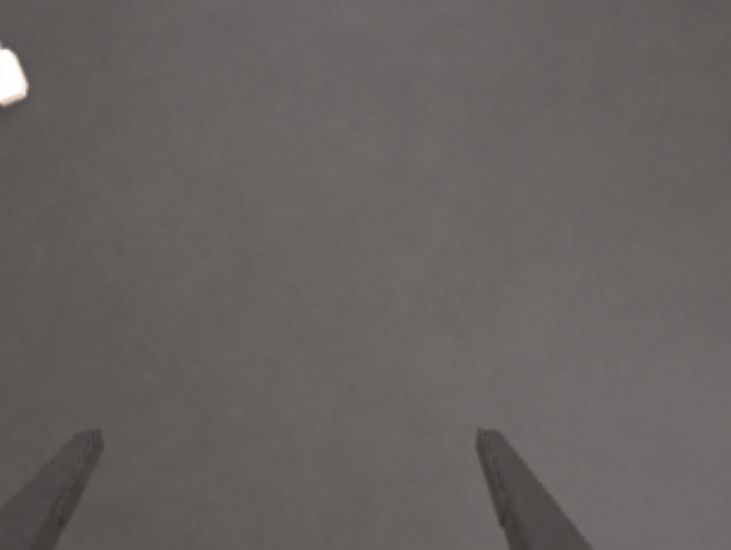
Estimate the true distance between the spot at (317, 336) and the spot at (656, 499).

0.212 m

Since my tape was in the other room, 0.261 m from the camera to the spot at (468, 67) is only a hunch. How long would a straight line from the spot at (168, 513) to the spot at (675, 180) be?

0.34 m

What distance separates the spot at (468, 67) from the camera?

0.366 m

